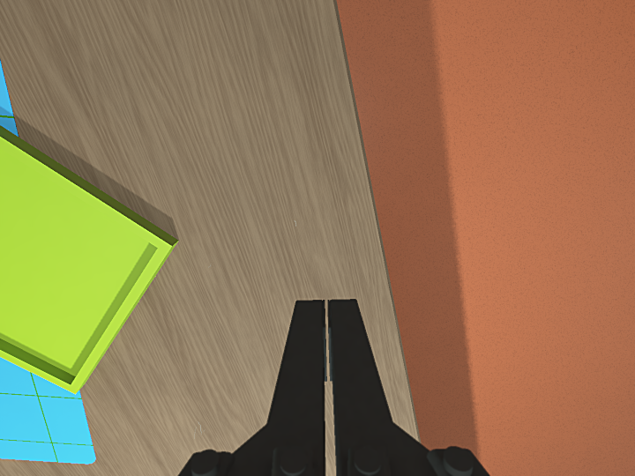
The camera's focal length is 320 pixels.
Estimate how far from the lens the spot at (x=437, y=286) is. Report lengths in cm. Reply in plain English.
Roughly 100.2 cm.

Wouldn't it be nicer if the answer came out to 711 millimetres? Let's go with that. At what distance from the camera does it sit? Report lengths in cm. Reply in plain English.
It's roughly 100.2 cm from the lens.

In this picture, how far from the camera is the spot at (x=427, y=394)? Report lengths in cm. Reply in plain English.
Estimated at 115.6 cm.

